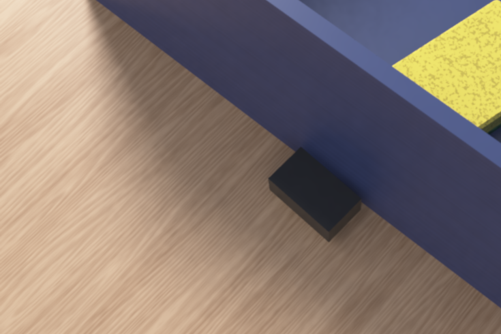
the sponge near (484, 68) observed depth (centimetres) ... 66.9
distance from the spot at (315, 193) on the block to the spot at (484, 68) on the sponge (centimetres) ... 13.6
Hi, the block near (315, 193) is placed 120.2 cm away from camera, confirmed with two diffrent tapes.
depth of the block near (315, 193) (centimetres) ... 120.2
